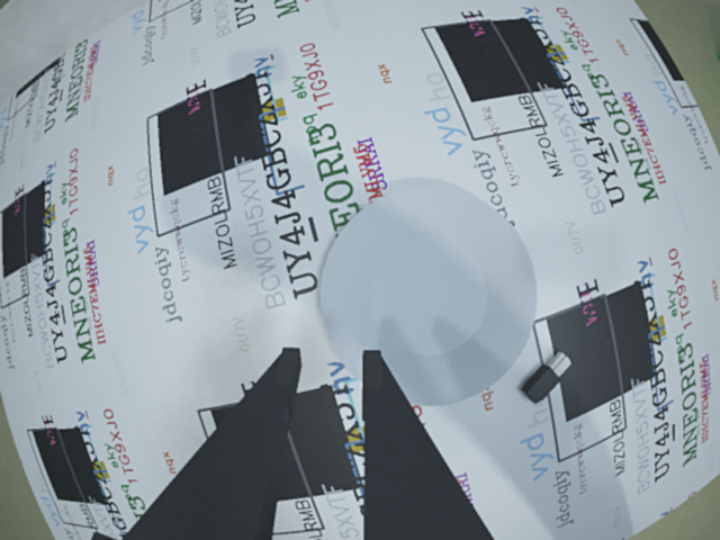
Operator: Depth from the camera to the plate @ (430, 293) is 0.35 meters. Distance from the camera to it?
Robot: It's 0.35 meters away.
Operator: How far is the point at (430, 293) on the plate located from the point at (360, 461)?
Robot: I get 0.191 meters.
